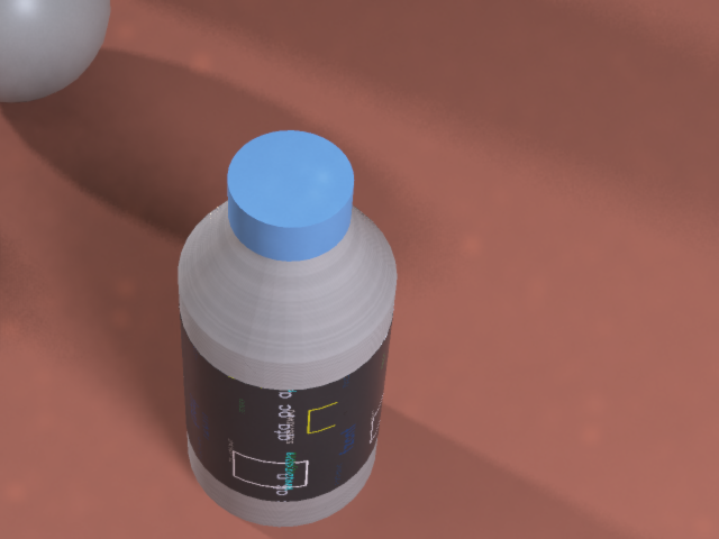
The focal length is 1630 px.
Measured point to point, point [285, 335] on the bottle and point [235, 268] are 2 cm apart.
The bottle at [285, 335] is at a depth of 39.6 cm.
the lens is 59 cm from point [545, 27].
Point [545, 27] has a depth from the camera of 59 cm.
